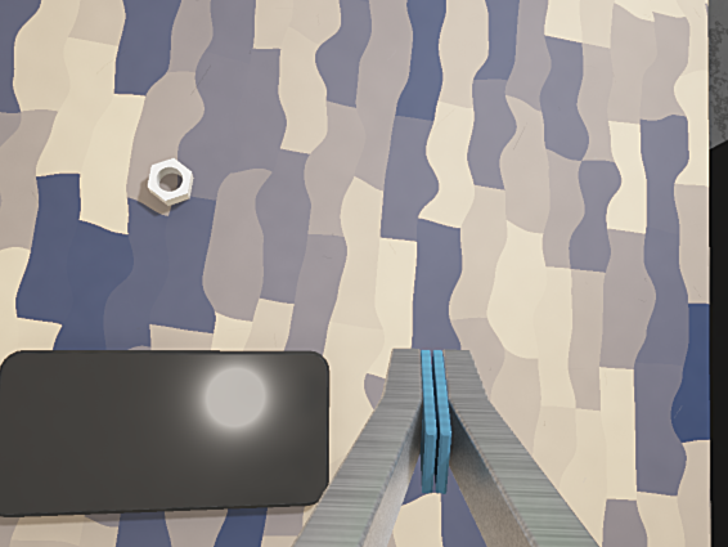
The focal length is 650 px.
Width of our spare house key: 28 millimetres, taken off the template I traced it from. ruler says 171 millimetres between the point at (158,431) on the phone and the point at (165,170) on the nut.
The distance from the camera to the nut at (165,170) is 437 millimetres.
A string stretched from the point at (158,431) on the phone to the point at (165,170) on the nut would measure 171 millimetres.
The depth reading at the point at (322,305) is 447 millimetres.
